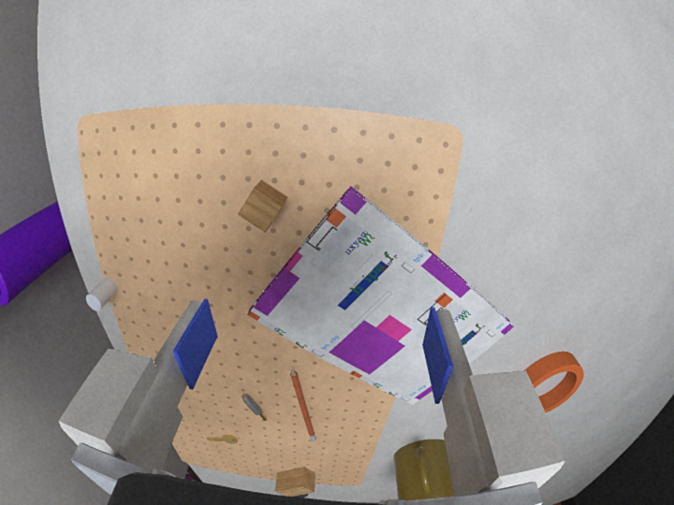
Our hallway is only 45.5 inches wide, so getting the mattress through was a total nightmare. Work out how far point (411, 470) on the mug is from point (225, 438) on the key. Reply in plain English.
Straight line: 10.1 inches.
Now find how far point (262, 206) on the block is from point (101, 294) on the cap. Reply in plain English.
7.5 inches or so.
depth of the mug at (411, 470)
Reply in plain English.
It's 13.7 inches away.
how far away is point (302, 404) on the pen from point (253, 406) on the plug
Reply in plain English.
My estimate is 2.3 inches.
